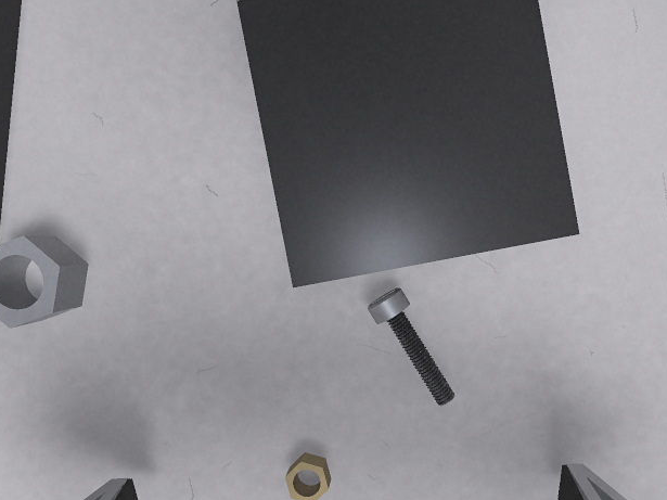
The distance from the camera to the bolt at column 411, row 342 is 10.7 cm.
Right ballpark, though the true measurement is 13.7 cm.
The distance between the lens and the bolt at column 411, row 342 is 13.7 cm.
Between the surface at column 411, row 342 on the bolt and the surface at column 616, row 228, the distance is 7.5 cm.
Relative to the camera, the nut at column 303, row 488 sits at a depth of 14.9 cm.
